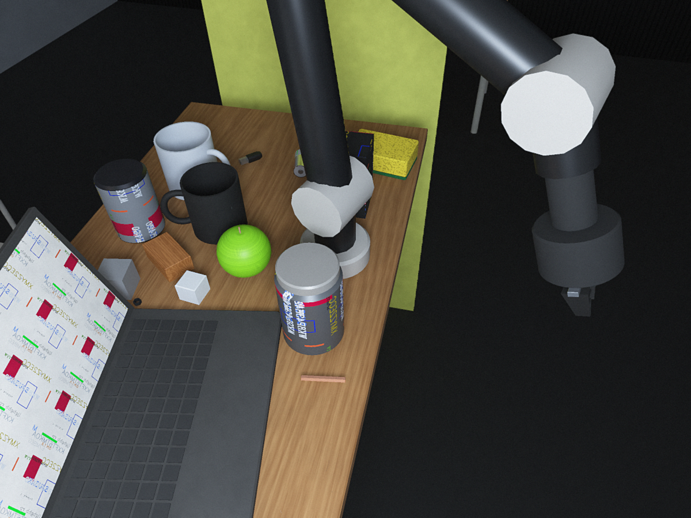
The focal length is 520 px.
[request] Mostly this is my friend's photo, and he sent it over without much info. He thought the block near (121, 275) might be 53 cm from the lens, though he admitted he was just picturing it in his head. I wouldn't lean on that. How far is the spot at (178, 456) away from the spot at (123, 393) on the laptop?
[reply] 11 cm
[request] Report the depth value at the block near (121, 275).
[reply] 70.1 cm
